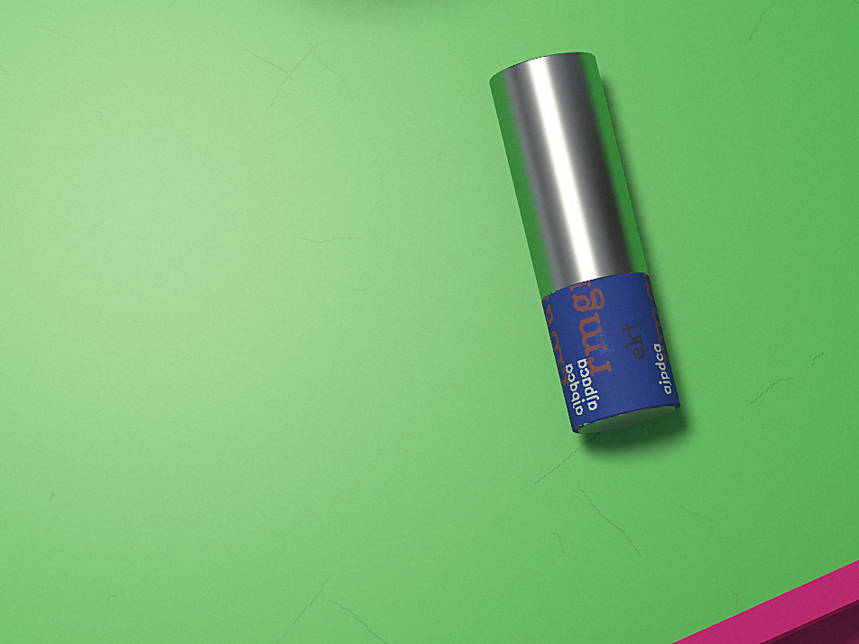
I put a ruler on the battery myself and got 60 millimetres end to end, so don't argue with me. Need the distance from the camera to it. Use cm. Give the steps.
Real size = 6.0 cm (your figure)
Endpoints: (539, 57), (628, 425)
Size in pixels = √((628 - 539)² + (425 - 57)²) = 379 px
Focal length ≈ 3320 px
Distance = focal length · real size / size in pixels = 3320 · 6.0 / 379 = 52.6 cm
